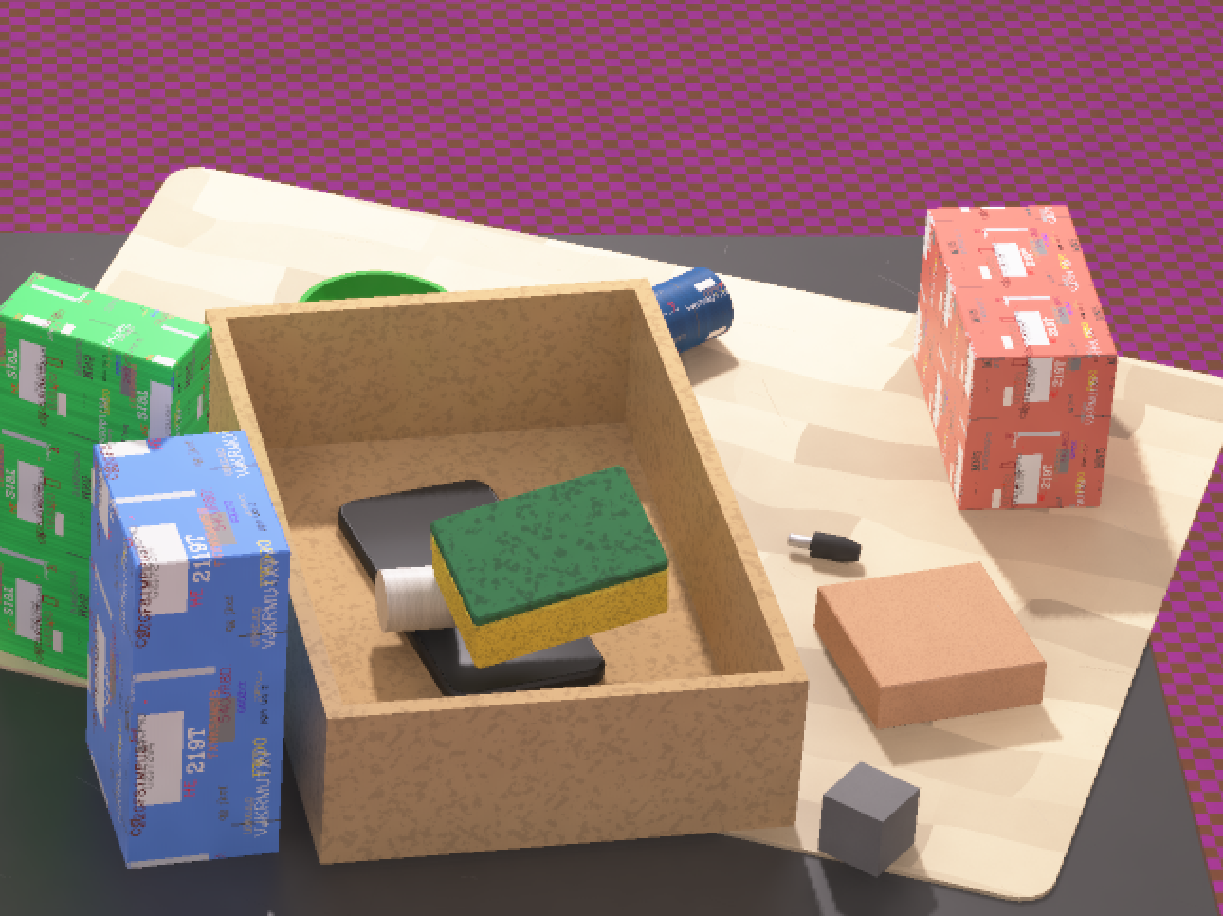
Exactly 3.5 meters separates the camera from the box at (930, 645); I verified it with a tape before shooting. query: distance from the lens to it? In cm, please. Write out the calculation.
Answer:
Distance = 350.0 cm (from the question)
There's nothing to calculate: the depth is 350.0 cm.
